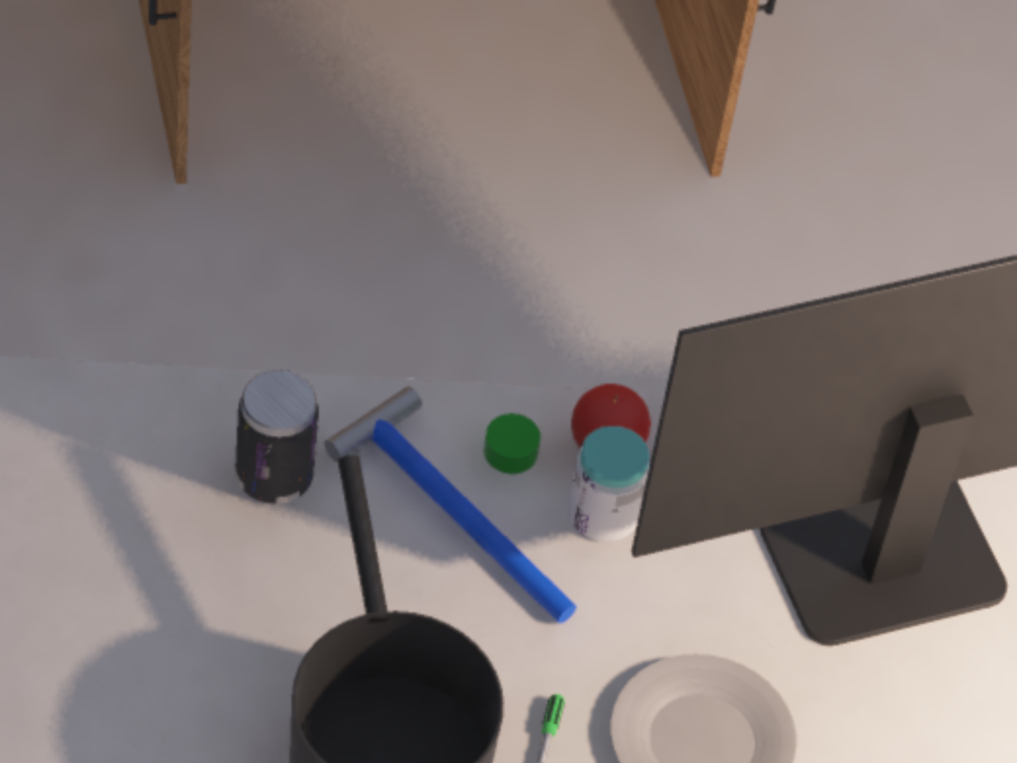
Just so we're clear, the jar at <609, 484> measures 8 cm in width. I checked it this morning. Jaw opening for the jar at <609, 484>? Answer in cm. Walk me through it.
Physical size ≈ 8.0 cm (given)
No estimate is needed, so the answer is 8.0 cm.
